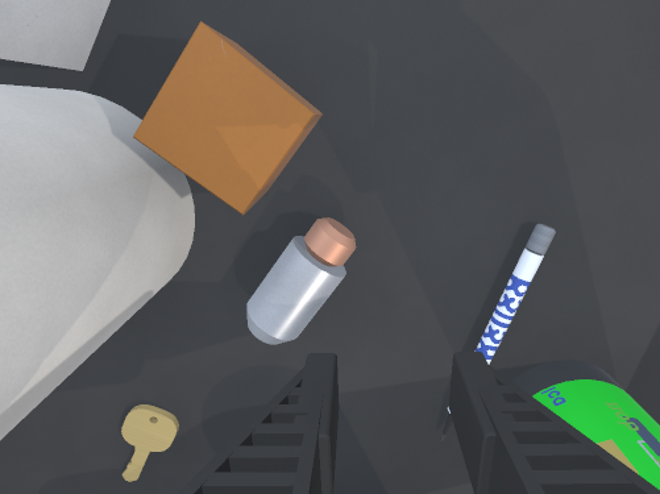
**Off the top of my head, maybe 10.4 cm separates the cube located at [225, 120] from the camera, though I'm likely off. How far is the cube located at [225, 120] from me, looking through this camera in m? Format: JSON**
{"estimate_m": 0.118}

